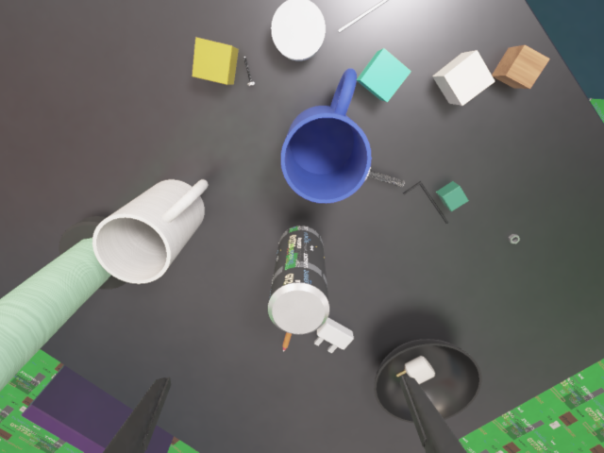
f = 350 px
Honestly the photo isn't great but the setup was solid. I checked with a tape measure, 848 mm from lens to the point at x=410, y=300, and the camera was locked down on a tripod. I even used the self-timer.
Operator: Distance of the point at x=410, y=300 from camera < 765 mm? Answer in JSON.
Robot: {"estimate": false}
